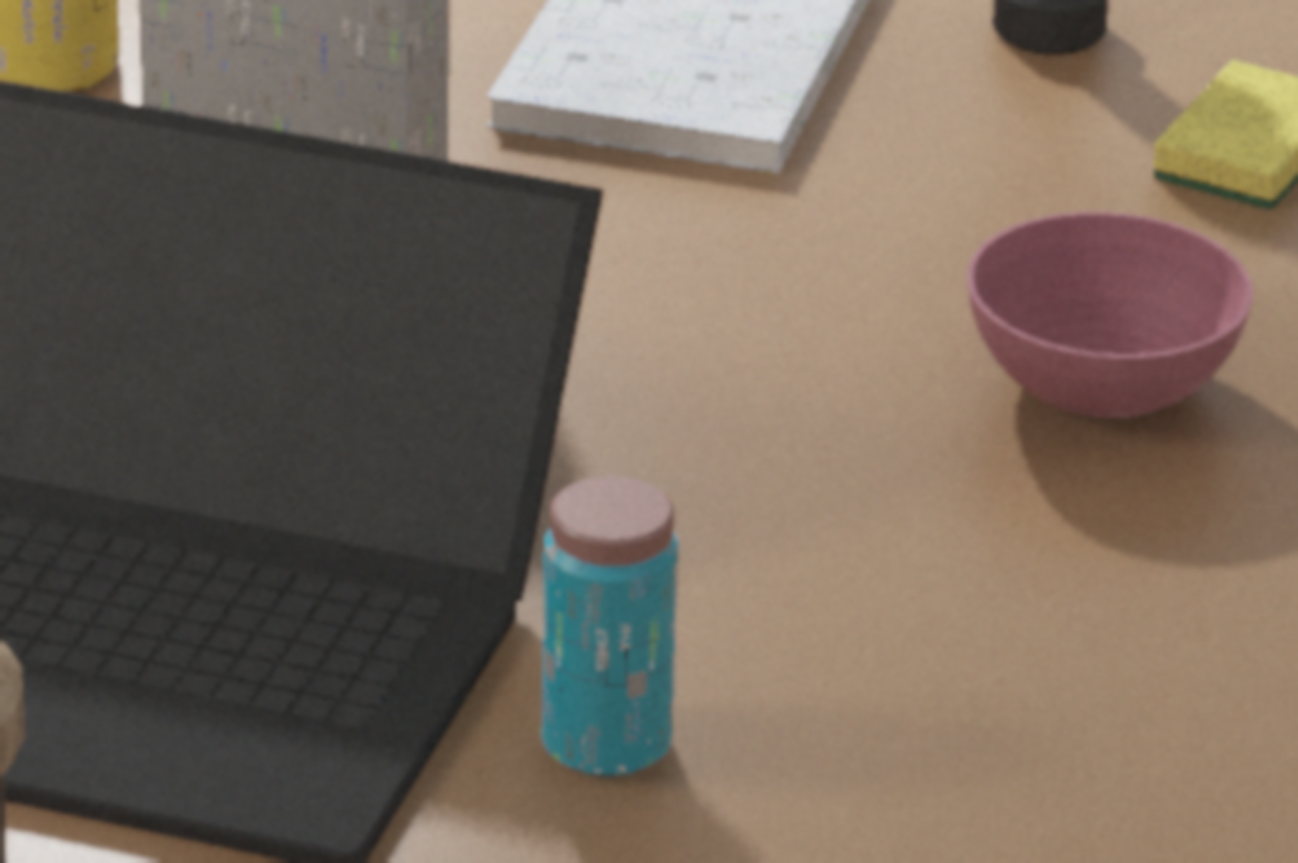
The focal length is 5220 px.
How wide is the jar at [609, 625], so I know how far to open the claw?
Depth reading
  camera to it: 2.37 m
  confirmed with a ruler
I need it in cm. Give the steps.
Depth ≈ 237.0 cm (from the question)
Edges: (543, 625), (674, 625)
Size in the image = 674 - 543 = 131 px
True size = depth * size in the image / focal length = 237.0 * 131 / 5220 = 5.9 cm
